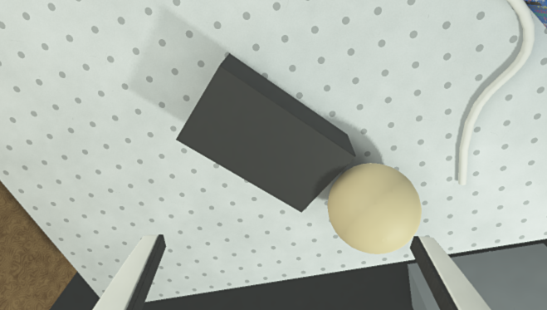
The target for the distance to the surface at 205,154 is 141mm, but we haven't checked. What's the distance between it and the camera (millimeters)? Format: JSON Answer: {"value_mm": 237}
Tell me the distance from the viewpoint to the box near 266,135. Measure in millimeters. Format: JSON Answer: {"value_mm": 227}
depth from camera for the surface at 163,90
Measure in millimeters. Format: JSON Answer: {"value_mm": 254}
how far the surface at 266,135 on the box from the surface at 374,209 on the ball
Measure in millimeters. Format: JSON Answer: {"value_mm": 95}
